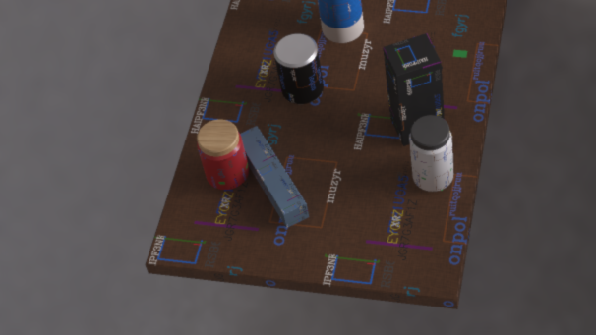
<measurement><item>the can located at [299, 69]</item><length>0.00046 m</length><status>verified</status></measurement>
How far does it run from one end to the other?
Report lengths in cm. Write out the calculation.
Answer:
0.00046 m can't be right, so I'll go by the picture.
Depth ≈ 236.7 cm
Edges: (293, 34), (304, 103)
Span in the image = √((304 − 293)² + (103 − 34)²) = 70 px
Focal length ≈ 1380 px
Actual span = depth × span in the image ÷ focal length = 236.7 × 70 ÷ 1380 = 12.0 cm
